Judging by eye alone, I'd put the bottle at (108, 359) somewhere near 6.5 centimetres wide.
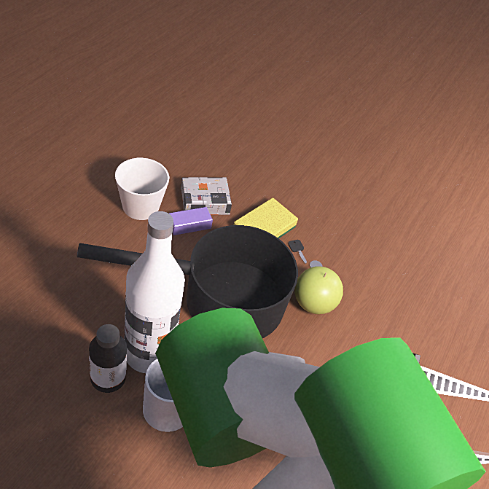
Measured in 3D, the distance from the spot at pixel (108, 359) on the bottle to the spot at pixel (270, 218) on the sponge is 43.2 centimetres.
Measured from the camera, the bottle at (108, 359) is 89.6 centimetres away.
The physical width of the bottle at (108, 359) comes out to 4.8 centimetres.
